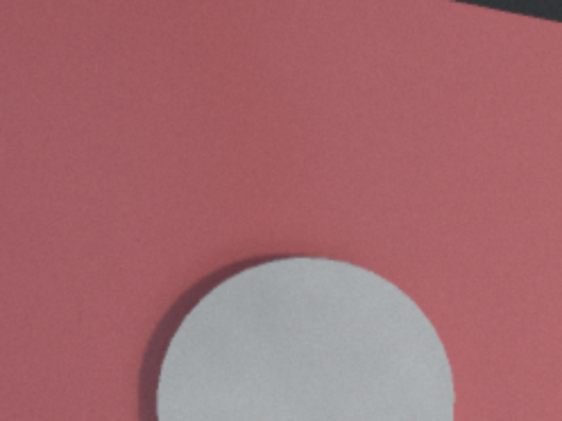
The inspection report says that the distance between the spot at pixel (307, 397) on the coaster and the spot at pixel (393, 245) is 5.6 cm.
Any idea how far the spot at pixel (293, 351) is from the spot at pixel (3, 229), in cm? 10 cm
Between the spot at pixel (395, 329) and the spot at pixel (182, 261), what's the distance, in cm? 7.1 cm
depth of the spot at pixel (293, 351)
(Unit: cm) 25.5 cm
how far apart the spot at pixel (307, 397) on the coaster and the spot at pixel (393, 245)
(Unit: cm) 5.6 cm
